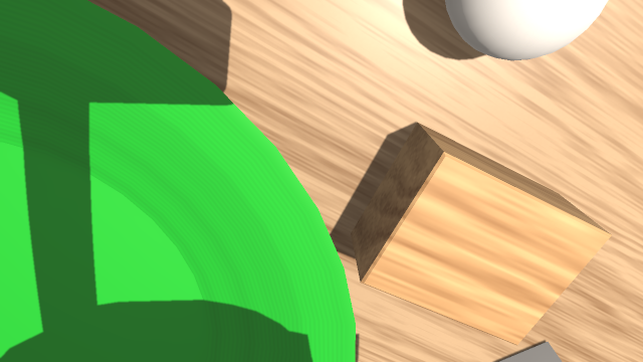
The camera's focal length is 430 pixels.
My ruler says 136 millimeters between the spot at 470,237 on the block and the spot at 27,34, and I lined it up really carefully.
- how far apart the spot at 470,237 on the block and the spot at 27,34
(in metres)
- 0.136 m
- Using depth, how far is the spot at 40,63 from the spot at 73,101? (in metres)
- 0.013 m
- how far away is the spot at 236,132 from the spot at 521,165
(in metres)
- 0.103 m
